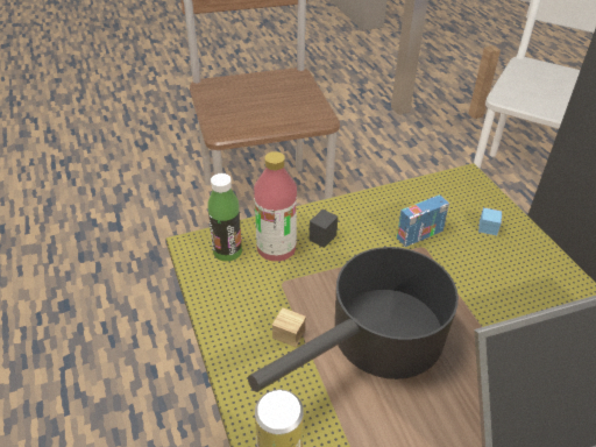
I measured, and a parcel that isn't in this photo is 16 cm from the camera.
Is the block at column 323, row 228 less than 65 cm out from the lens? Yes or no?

no

